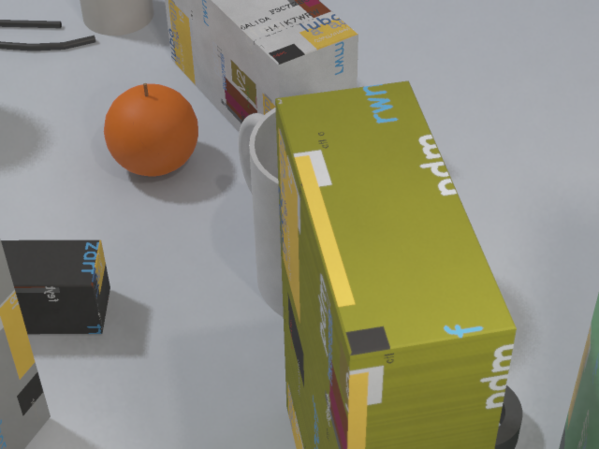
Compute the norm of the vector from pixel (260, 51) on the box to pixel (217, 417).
0.247 m.
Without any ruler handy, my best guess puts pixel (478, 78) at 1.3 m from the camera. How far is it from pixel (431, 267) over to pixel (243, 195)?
0.382 m.
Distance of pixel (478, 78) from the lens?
0.892 m.
